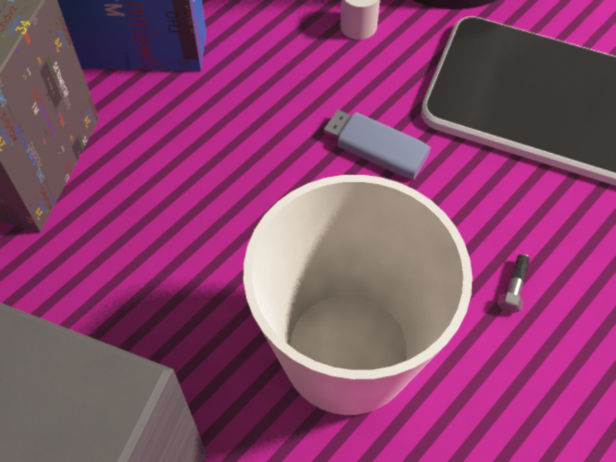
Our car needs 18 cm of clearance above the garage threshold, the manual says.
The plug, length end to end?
5.2 cm.
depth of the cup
36.1 cm.
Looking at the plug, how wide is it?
2 cm.
